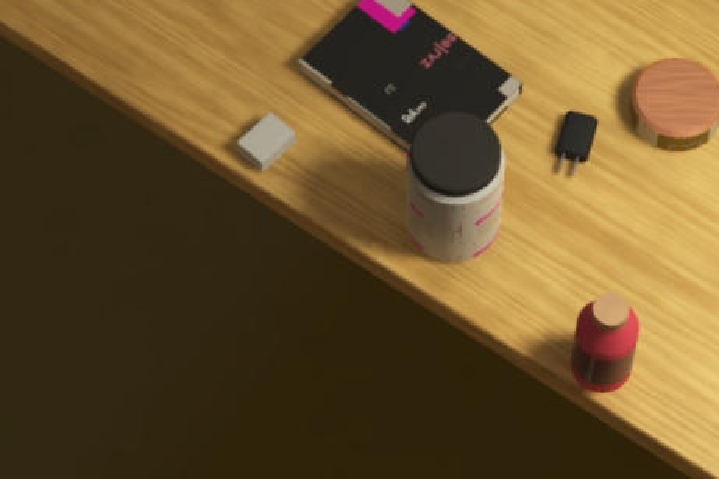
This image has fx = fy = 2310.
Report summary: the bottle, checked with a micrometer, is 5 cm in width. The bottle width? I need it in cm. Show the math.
Actual span ≈ 5.0 cm (from the question)
There's nothing to calculate: the width is 5.0 cm.
